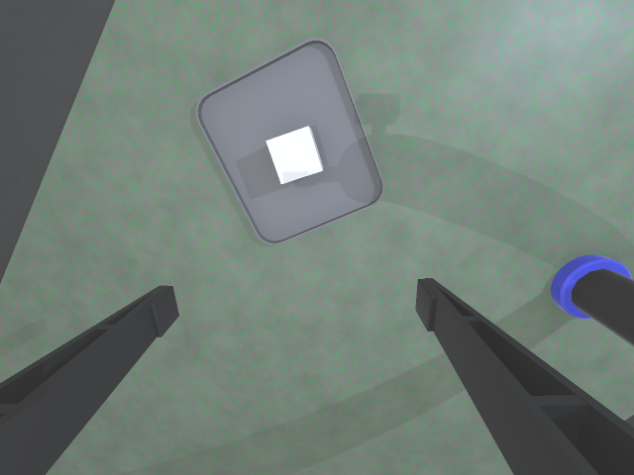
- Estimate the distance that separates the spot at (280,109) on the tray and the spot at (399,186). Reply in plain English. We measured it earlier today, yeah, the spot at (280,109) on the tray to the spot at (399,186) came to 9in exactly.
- Based on your figure, 9in.
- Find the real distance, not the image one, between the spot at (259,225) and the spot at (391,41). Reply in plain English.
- It comes to 14in.
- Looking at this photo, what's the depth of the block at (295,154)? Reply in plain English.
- Depth: 16in.
